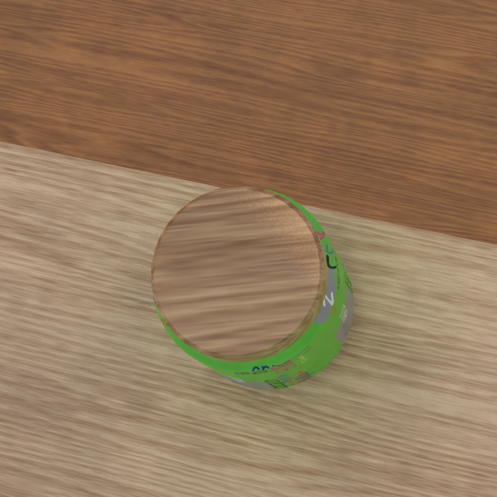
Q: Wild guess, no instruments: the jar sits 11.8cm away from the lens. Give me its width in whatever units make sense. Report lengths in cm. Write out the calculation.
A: Depth ~ 72.3 cm
Opposite edges: (170, 336), (330, 242)
Apparent span = sqrt((330 - 170)**2 + (336 - 242)**2) = 186 px
Focal length ~ 1580 px
True span = depth * apparent span / focal length = 72.3 * 186 / 1580 = 8.5 cm
